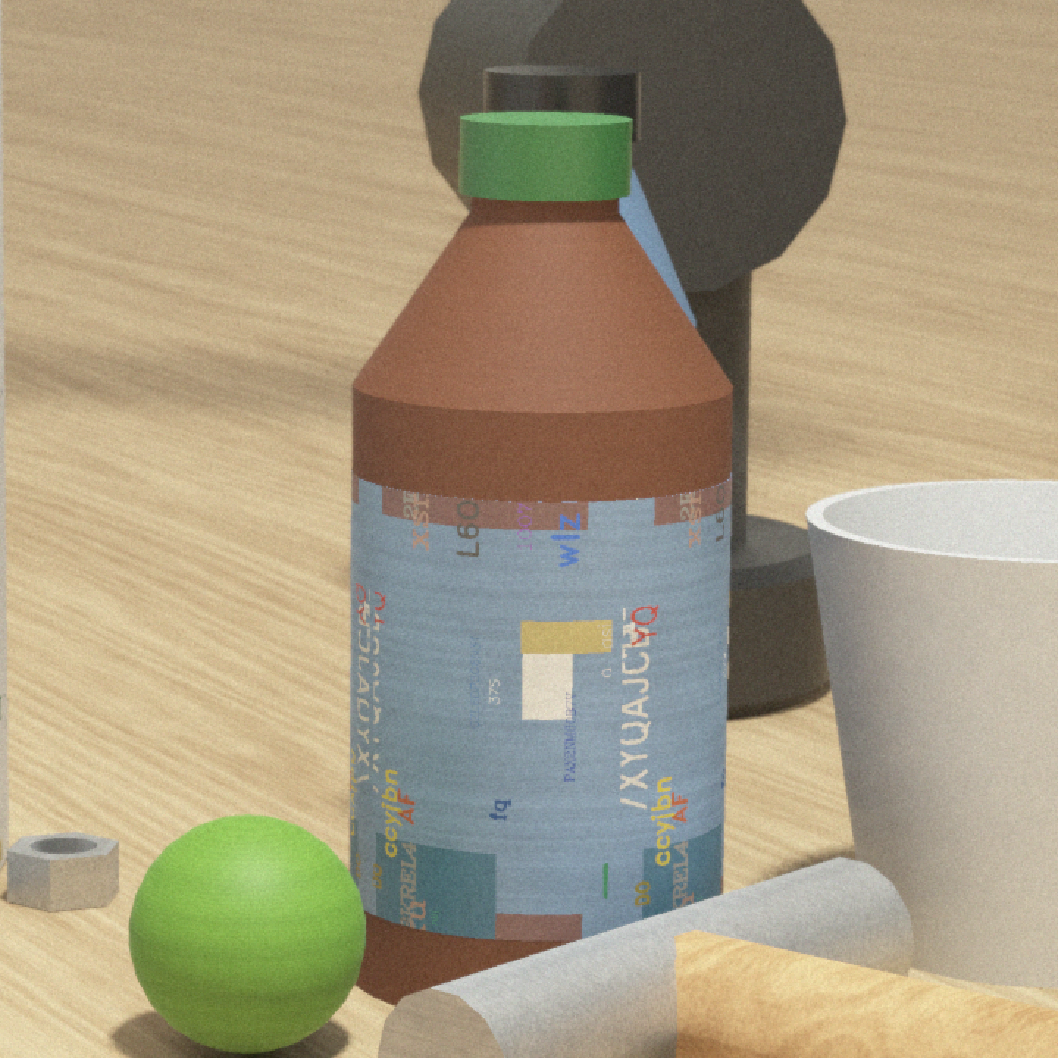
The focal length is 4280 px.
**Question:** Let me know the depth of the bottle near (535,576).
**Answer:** The range from the camera to the bottle near (535,576) is 72.3 cm.

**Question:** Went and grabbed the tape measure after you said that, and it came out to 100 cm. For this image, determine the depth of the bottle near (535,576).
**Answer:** Seen from the camera, the bottle near (535,576) lies at a depth of 100 cm.

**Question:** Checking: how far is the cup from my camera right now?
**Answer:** Measured from the camera, the cup is 103.3 cm away.

